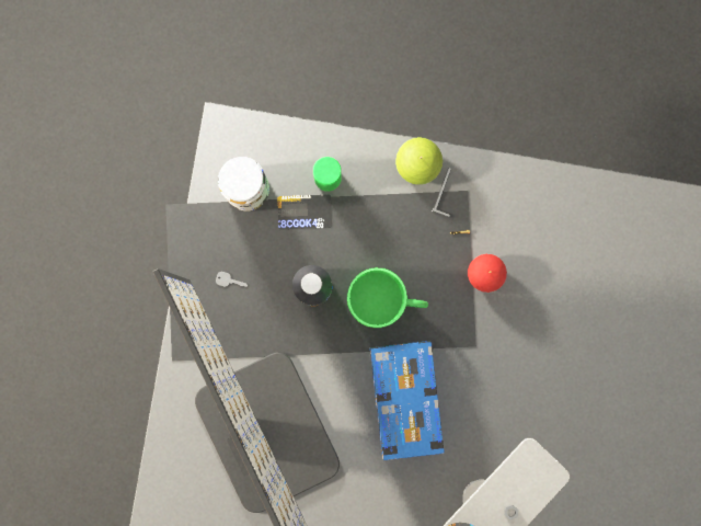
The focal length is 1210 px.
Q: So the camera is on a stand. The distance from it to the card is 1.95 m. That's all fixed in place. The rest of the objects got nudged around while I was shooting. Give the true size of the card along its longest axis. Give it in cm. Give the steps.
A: Depth = 195.0 cm (your figure)
Edge pixels: (279, 213), (330, 210)
Size in pixels = √((330 - 279)² + (213 - 210)²) = 51 px
Actual size = depth · size in pixels / focal length = 195.0 · 51 / 1210 = 8.2 cm
